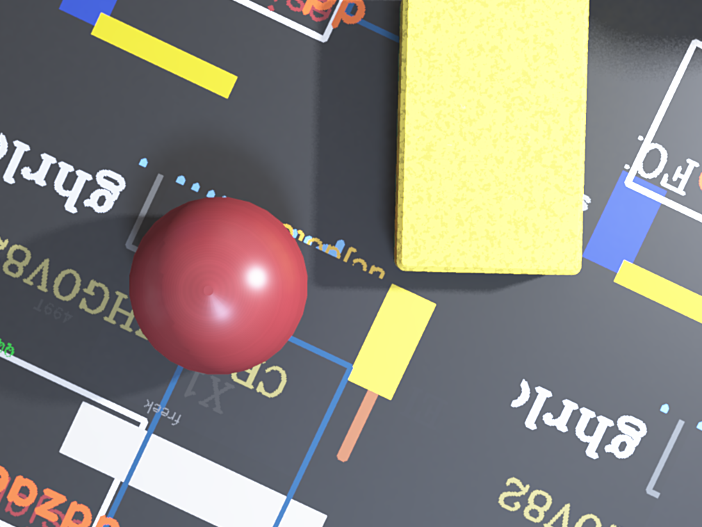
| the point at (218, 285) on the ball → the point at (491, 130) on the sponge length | 12 centimetres |
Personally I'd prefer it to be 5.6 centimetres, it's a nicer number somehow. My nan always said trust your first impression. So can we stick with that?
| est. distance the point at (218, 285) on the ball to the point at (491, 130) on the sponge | 12 centimetres |
